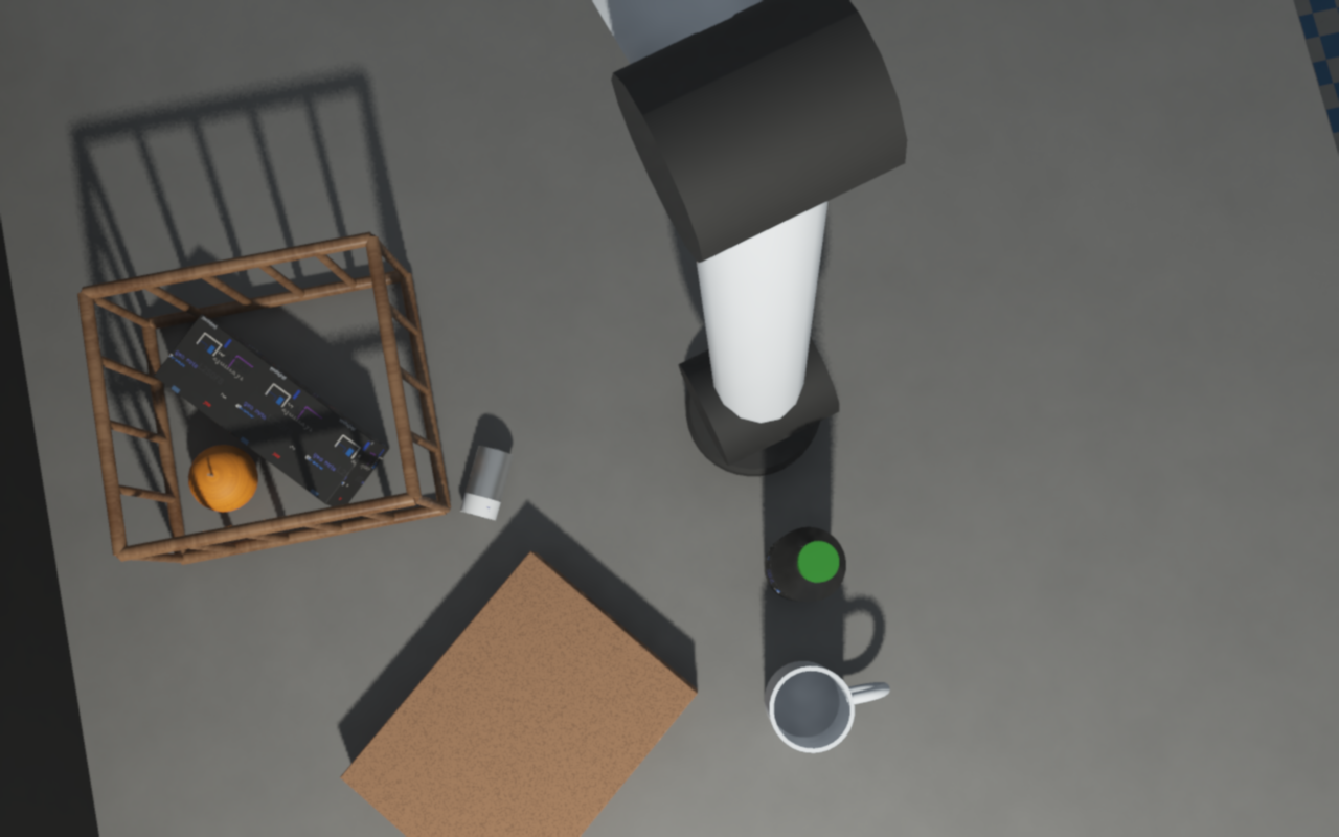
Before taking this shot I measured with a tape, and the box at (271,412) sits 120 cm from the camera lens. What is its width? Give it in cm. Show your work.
Distance = 120.0 cm (given)
Opposite edges: (246, 445), (295, 380)
Size in the image = sqrt((295 - 246)^2 + (445 - 380)^2) = 81 px
Focal length ≈ 1380 px
Real size = distance * size in the image / focal length = 120.0 * 81 / 1380 = 7.0 cm
